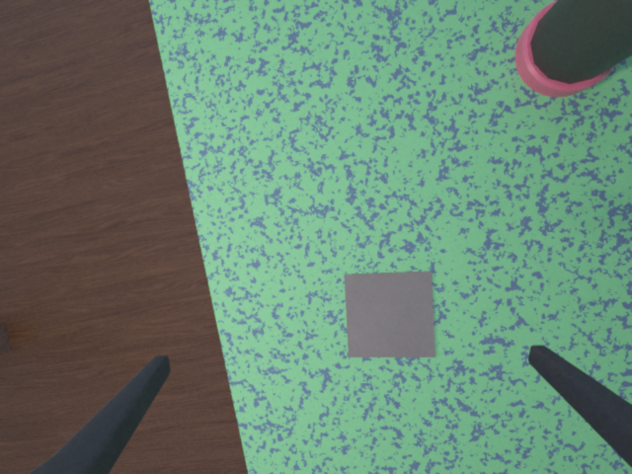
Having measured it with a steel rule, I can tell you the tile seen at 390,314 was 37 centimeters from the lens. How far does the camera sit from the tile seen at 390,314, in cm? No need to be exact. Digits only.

37

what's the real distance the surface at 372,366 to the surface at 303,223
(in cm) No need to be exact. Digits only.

18

